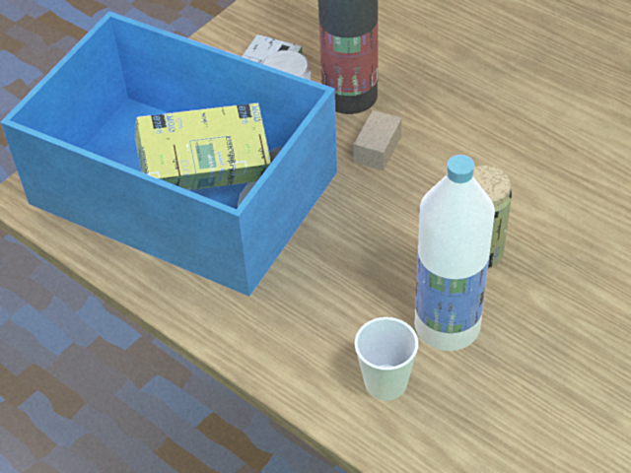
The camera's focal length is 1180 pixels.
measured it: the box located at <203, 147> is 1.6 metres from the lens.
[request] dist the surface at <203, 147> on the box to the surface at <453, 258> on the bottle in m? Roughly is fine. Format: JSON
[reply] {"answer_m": 0.4}
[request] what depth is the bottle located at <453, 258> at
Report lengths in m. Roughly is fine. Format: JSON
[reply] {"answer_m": 1.4}
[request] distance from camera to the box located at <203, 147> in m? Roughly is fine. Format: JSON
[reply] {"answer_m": 1.6}
